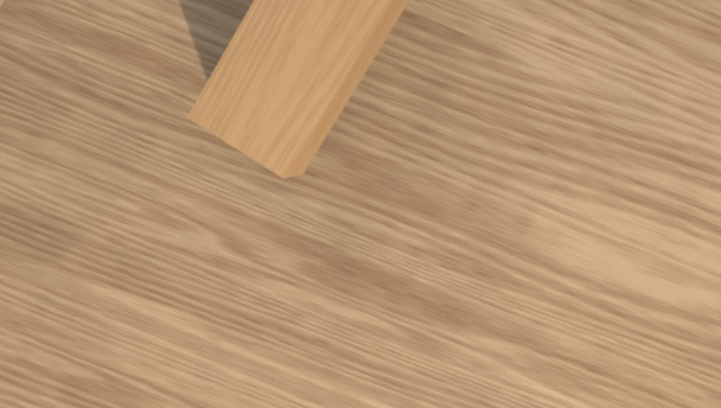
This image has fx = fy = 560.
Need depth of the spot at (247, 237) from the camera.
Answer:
About 8.7 inches.
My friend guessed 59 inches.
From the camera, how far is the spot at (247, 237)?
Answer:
About 8.7 inches.
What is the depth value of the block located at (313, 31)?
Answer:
About 7 inches.
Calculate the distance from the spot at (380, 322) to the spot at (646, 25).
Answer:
About 5.9 inches.
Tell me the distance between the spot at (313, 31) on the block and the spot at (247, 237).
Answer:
About 3.4 inches.
